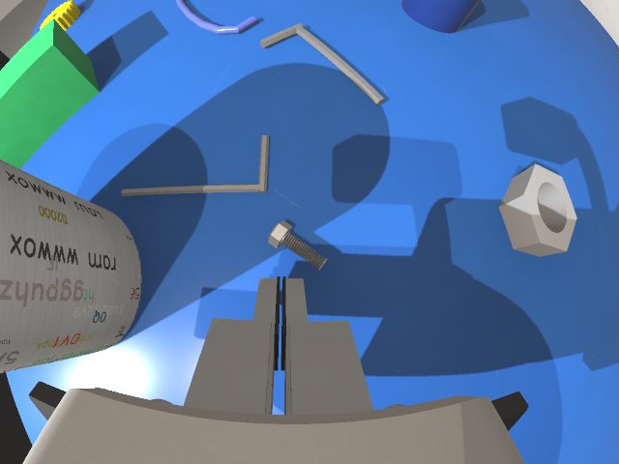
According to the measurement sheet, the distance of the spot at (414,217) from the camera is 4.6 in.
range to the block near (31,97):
3.6 in
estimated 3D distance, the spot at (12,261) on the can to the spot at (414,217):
5.5 in
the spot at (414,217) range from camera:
4.6 in
